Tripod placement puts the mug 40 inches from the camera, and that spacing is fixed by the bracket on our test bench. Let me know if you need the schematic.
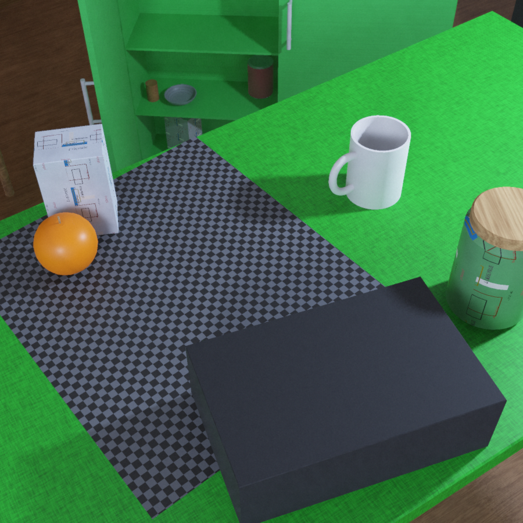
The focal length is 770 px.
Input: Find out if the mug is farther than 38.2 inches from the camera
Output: Yes.
